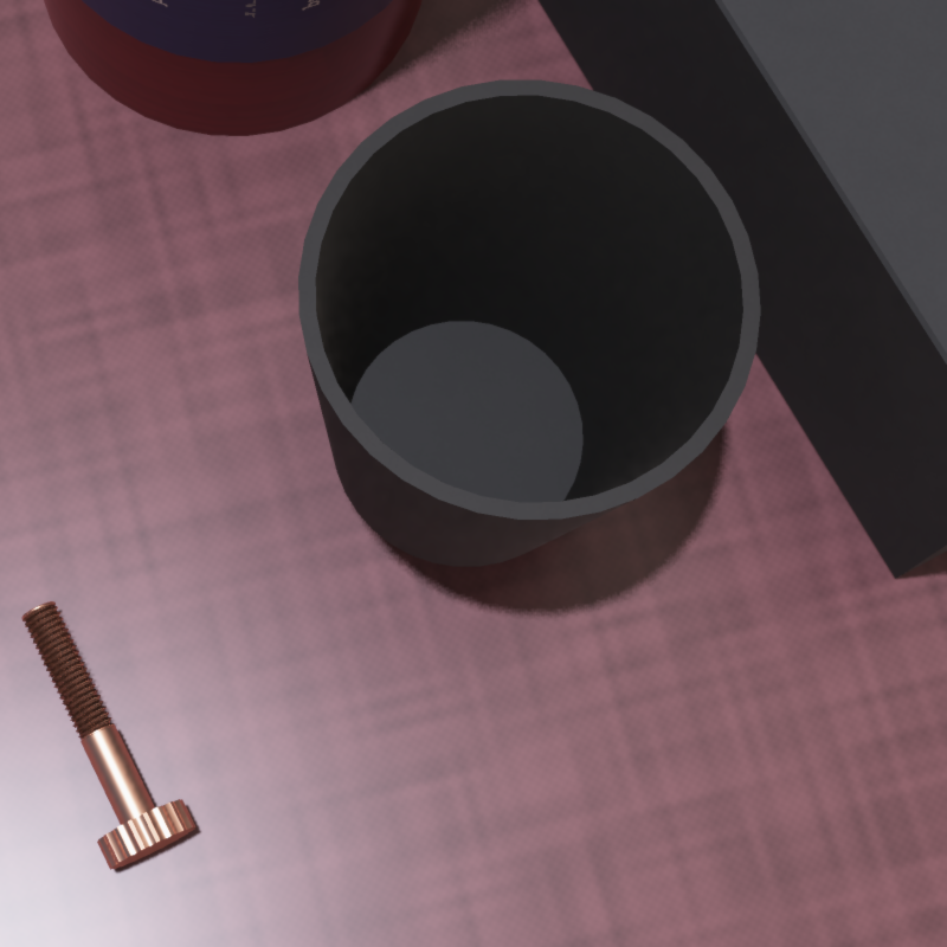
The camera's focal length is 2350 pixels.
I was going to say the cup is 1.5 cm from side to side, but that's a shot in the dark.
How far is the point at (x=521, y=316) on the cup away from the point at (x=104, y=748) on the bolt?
12.6 cm

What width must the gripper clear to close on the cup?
8.1 cm

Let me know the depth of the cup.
49.7 cm

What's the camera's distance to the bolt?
47.3 cm

